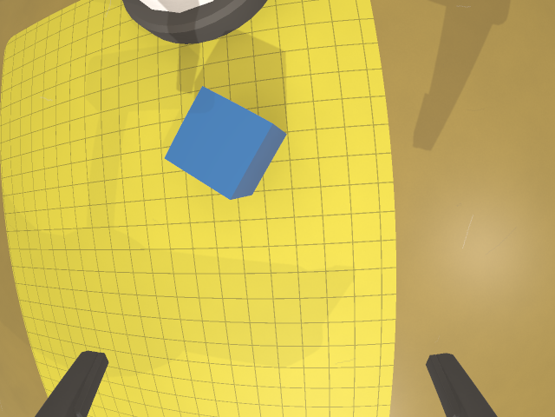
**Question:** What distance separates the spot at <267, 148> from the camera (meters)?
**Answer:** About 0.145 m.

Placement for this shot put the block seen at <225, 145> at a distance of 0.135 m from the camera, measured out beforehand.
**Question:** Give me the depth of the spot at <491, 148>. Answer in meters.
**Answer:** About 0.147 m.

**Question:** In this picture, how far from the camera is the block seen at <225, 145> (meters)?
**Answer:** 0.135 m.

